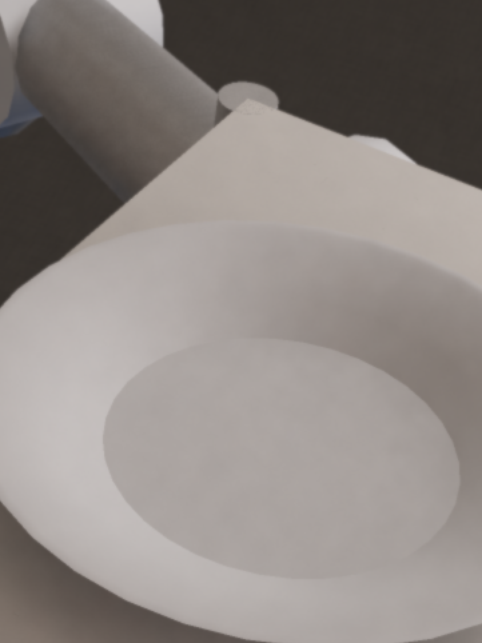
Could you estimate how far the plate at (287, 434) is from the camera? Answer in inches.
22.1 in
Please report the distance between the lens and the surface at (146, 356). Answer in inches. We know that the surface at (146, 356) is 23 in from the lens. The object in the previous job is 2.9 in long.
23 in
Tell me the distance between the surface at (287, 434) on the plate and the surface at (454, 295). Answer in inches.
3 in
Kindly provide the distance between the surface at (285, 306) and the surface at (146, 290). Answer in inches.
1.7 in
